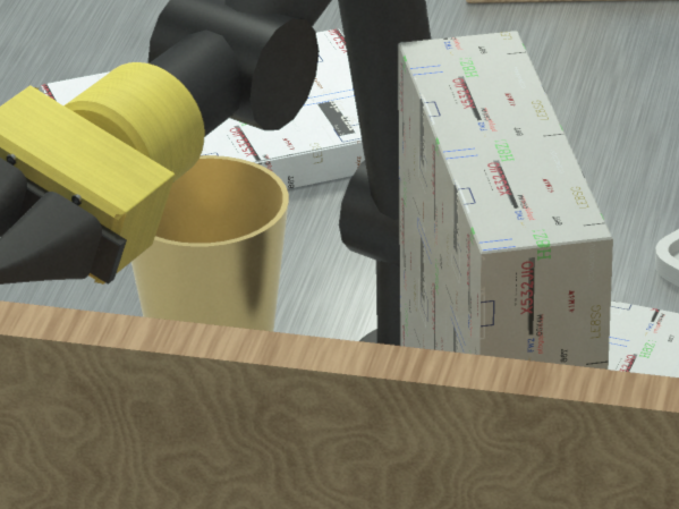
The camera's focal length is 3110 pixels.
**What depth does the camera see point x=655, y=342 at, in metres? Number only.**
1.67

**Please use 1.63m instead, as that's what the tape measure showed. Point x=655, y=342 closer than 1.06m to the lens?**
no

